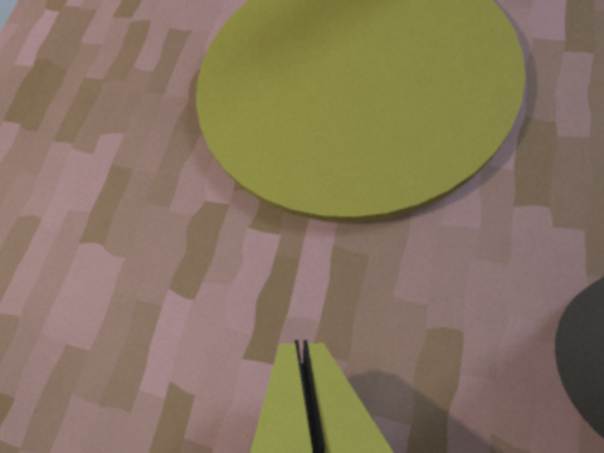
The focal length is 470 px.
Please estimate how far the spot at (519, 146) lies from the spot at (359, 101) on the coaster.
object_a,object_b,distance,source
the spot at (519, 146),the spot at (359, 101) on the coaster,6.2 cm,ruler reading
It comes to 6.2 cm.

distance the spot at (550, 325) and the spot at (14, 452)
Straight line: 18.7 cm.

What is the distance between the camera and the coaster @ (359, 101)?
That's 19.3 cm.

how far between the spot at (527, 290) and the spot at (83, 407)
I get 15.8 cm.

